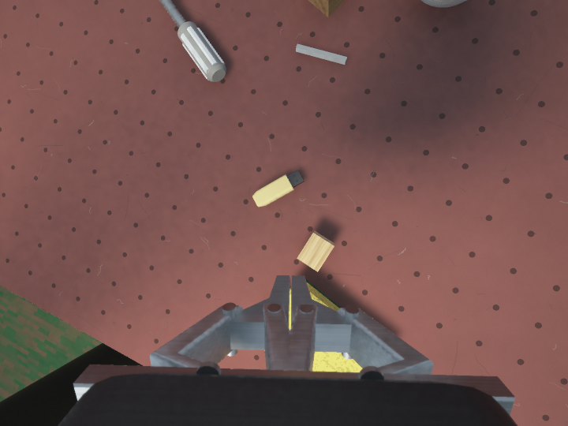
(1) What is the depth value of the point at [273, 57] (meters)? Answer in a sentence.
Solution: The point at [273, 57] has a depth from the camera of 0.257 meters.
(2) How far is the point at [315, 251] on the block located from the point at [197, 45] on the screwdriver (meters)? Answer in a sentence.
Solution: The 3D distance between the point at [315, 251] on the block and the point at [197, 45] on the screwdriver comes to 0.216 meters.
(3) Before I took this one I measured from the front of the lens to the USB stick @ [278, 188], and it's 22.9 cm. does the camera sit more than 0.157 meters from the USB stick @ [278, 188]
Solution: Yes.
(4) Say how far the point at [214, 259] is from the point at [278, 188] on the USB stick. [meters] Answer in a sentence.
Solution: The direct distance between the point at [278, 188] on the USB stick and the point at [214, 259] works out to 0.09 meters.
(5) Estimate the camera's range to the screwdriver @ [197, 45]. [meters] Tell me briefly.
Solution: The screwdriver @ [197, 45] sits 0.23 meters from the camera.
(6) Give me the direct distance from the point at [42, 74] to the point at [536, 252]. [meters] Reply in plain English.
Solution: Straight-line distance, the point at [42, 74] to the point at [536, 252]: 0.486 meters.
